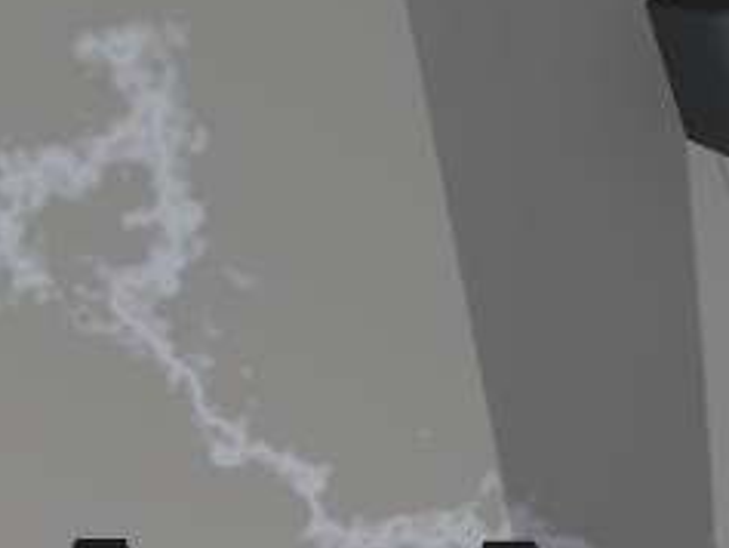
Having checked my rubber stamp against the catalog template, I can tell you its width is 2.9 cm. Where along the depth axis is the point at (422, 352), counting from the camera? About 26 cm
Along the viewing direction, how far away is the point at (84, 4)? About 21.8 cm
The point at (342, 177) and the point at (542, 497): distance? About 10.7 cm
